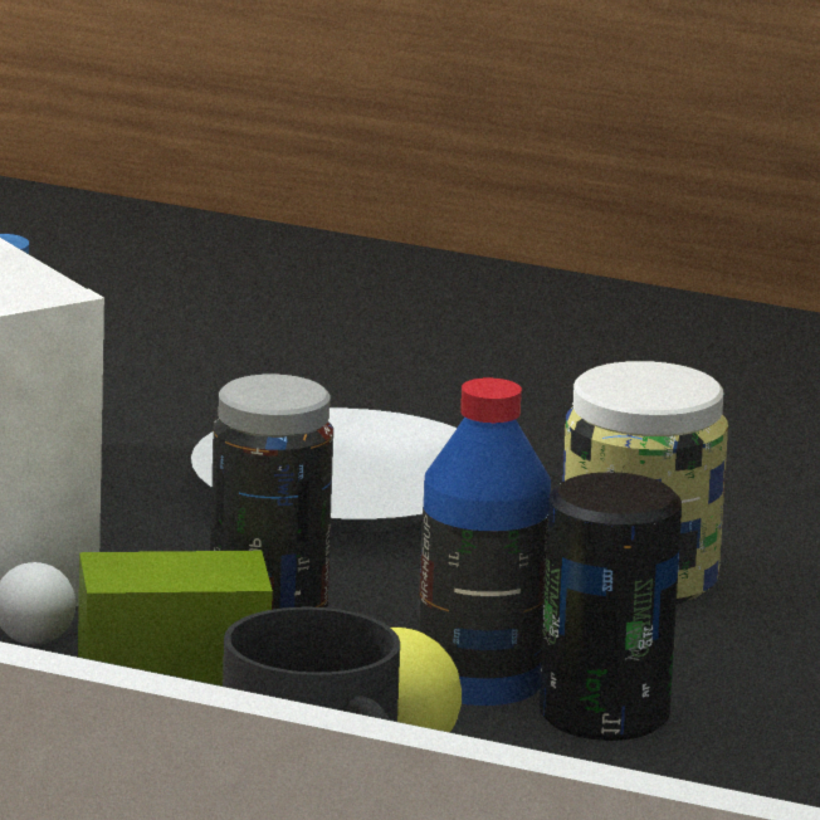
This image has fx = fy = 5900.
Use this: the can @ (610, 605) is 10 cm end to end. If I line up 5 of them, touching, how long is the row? Going by the figure you gave, it's 50 cm.
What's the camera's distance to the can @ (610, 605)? The depth is 220 cm.
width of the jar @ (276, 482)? 5 cm
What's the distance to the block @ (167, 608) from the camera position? 223 cm.
